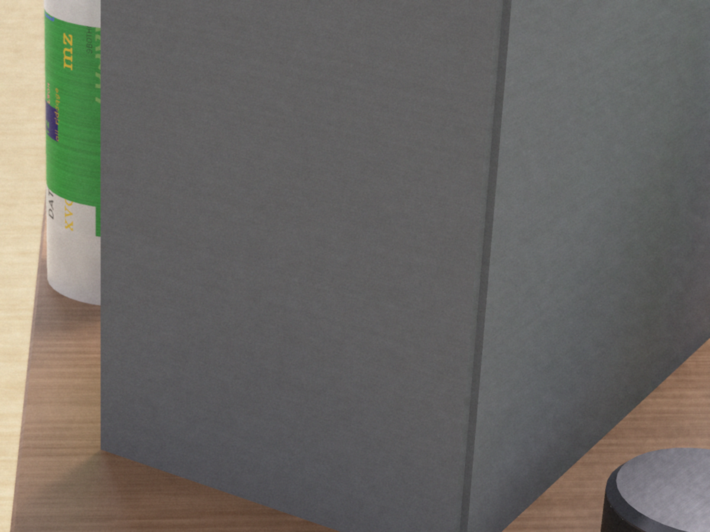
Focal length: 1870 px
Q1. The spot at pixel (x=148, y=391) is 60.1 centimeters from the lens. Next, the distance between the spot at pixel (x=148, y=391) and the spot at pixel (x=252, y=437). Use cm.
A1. Approx. 4.1 centimeters.

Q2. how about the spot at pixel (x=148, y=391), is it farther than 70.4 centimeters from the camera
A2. No.

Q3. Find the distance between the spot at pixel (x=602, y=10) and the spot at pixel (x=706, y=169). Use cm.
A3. Approx. 14 centimeters.

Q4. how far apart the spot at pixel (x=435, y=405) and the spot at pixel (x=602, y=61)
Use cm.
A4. Approx. 11.6 centimeters.

